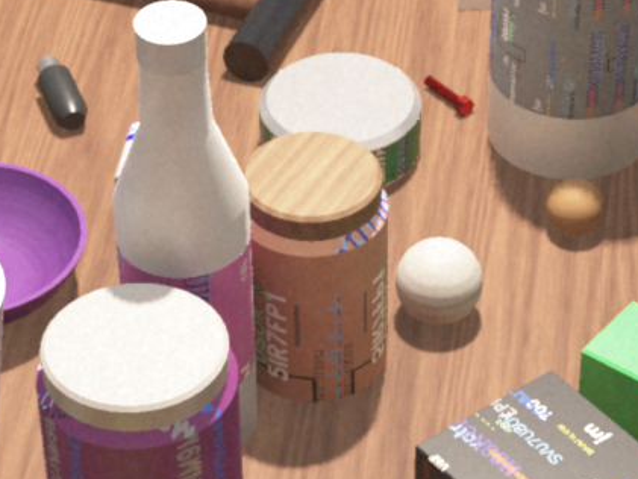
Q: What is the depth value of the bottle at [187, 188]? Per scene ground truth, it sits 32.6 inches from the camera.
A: Measured from the camera, the bottle at [187, 188] is 32.6 inches away.
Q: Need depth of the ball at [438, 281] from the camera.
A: The depth of the ball at [438, 281] is 36.5 inches.
